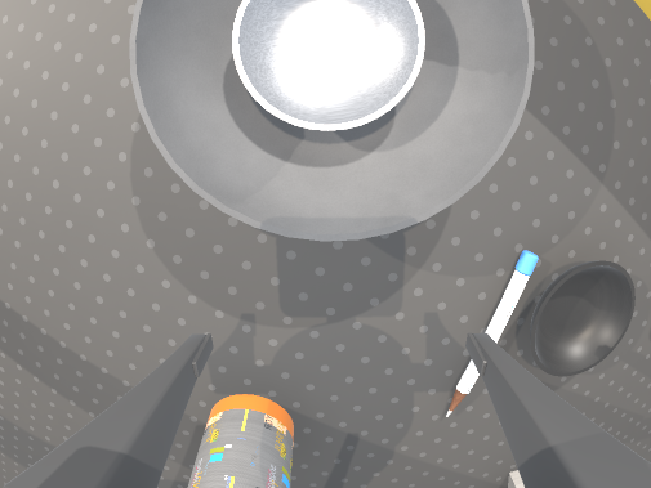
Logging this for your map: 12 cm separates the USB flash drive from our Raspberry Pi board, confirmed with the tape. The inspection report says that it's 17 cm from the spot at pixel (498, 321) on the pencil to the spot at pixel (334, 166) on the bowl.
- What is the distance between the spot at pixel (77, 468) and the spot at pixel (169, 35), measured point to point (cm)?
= 21
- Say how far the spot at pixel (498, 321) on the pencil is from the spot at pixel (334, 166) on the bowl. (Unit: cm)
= 17
